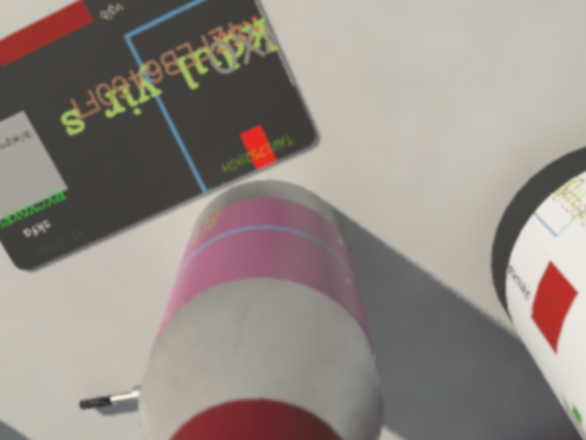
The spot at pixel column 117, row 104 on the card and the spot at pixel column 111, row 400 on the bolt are 8.1 centimeters apart.
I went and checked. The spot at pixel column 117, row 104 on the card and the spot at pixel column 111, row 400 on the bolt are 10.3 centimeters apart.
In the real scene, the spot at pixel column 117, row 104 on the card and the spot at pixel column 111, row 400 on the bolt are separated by 10.3 centimeters, point to point.
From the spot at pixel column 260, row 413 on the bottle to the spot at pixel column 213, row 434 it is 0.9 centimeters.
